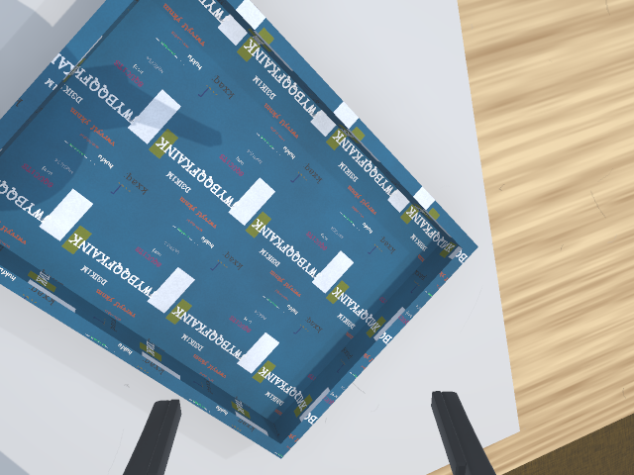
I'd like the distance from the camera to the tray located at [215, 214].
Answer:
27.3 cm
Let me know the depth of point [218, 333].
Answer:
29.3 cm
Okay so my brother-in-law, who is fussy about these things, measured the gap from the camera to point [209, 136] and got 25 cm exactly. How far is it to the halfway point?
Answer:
12.5 cm
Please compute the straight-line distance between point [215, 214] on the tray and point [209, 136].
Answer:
3.8 cm
